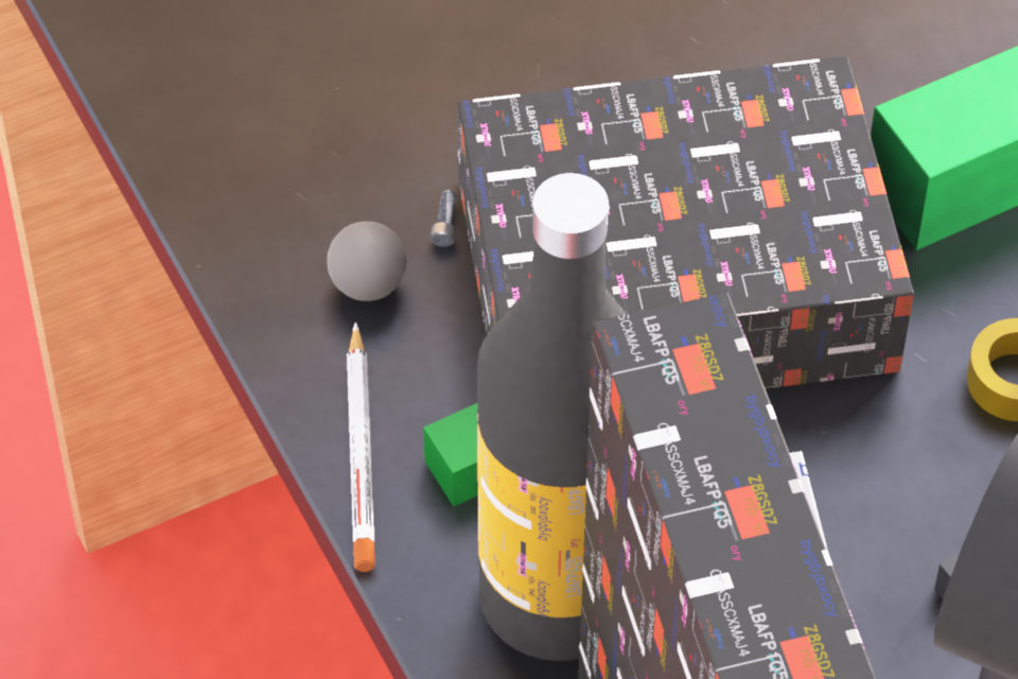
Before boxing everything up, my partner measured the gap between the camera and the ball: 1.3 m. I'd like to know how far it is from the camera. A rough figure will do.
1.3 m
